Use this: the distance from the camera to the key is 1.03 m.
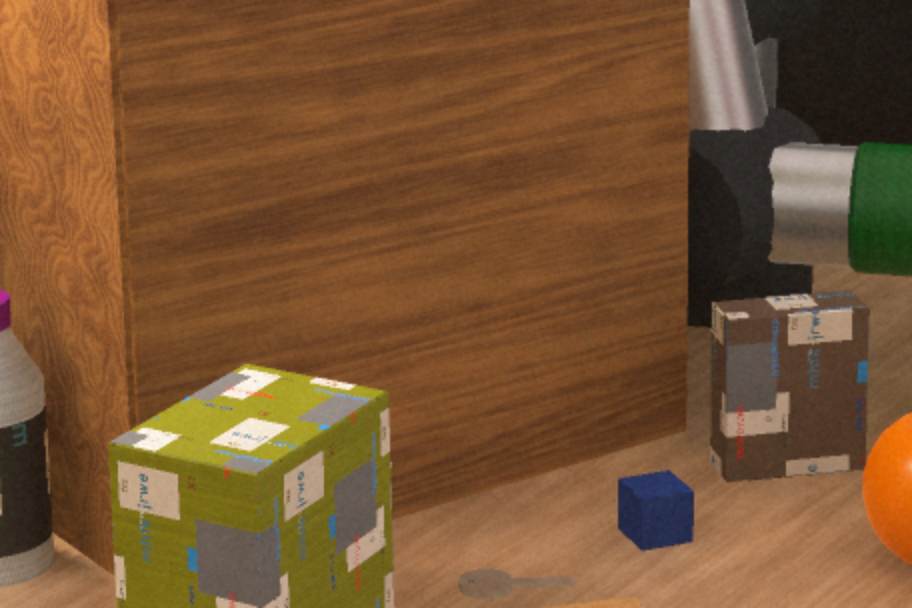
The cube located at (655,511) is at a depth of 1.06 m.
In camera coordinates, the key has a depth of 1.03 m.
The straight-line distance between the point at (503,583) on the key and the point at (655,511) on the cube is 0.07 m.
